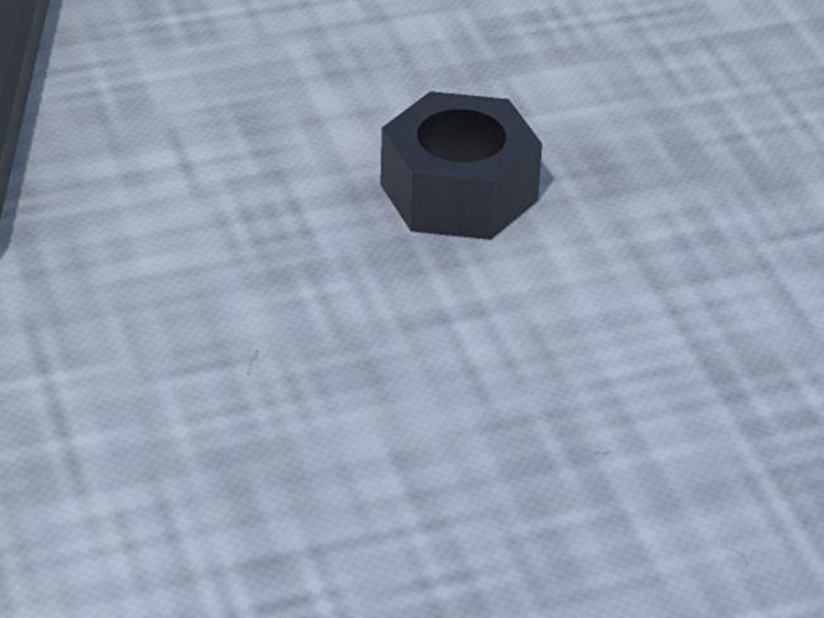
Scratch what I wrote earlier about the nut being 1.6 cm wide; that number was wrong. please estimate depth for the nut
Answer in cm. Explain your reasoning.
Actual size: about 2.9 cm
Endpoints: (381, 157), (539, 173)
Size in the image = sqrt((539 - 381)^2 + (173 - 157)^2) = 159 px
Focal length: about 2480 px
Distance from the camera = focal length * actual size / size in the image = 2480 * 2.9 / 159 = 45.2 cm
